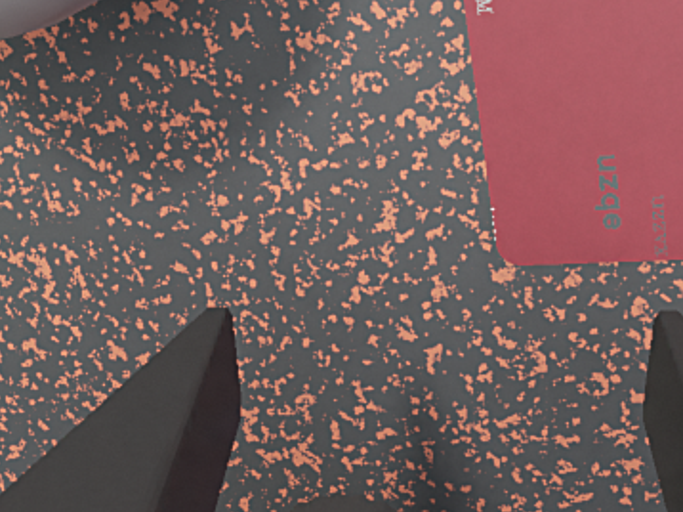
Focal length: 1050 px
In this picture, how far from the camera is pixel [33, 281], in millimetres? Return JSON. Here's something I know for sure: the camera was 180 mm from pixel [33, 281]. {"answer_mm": 180}
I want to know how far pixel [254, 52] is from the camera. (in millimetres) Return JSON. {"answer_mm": 150}
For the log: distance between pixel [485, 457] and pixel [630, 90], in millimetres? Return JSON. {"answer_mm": 62}
